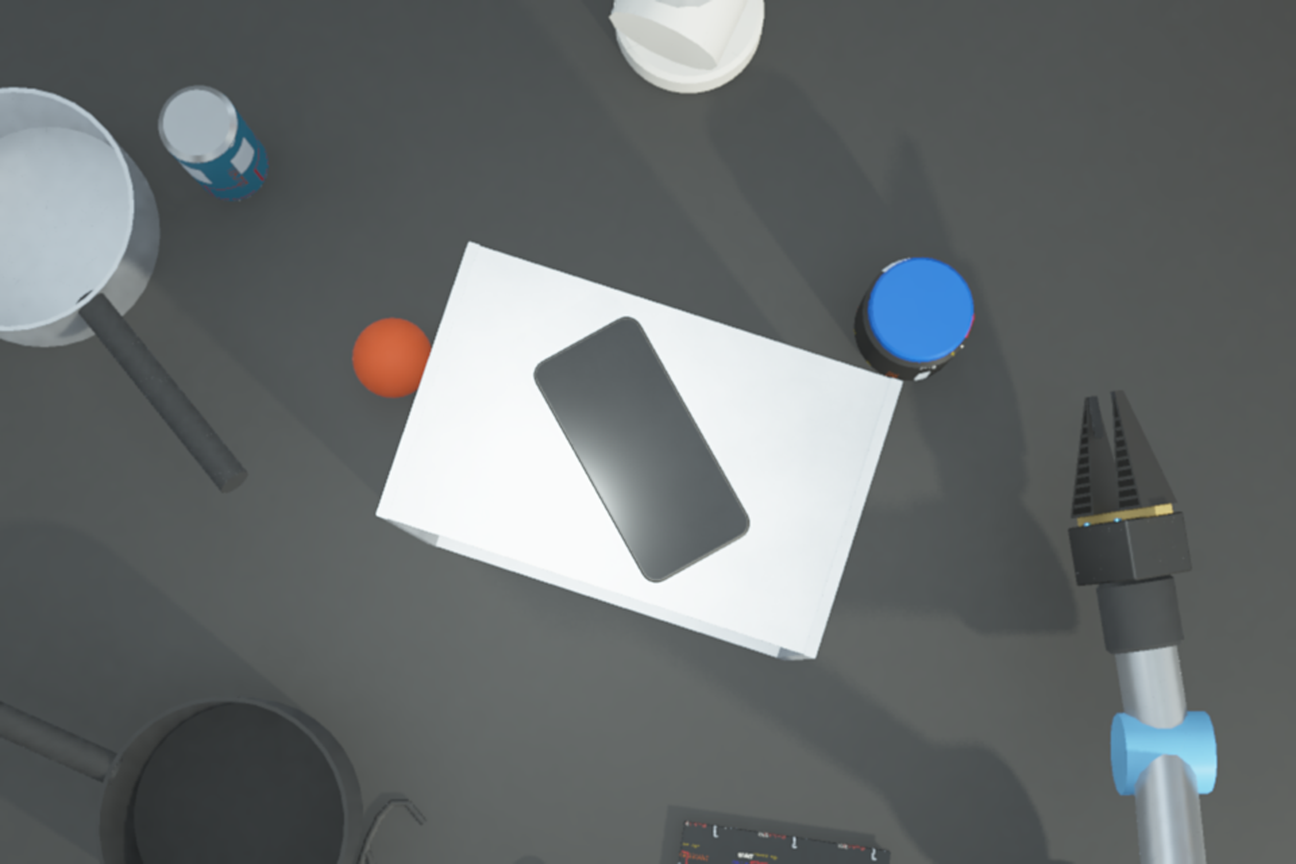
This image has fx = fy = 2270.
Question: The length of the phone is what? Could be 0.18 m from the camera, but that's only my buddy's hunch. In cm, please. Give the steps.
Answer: Distance ≈ 132.3 cm
Edges: (580, 338), (703, 559)
Size in the image = √((703 − 580)² + (559 − 338)²) = 253 px
Physical size = distance × size in the image ÷ focal length = 132.3 × 253 ÷ 2270 = 14.7 cm
